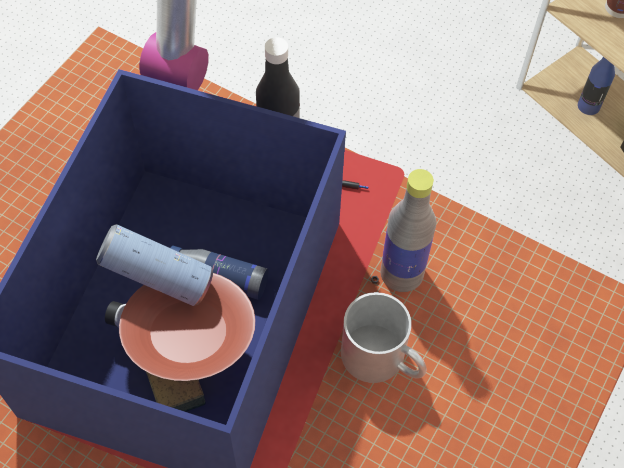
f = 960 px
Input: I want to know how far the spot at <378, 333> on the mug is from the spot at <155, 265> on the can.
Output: 0.316 m
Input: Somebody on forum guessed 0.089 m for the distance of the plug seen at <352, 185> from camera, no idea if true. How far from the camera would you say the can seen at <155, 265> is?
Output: Roughly 1.14 m.
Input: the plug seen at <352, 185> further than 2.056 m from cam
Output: No
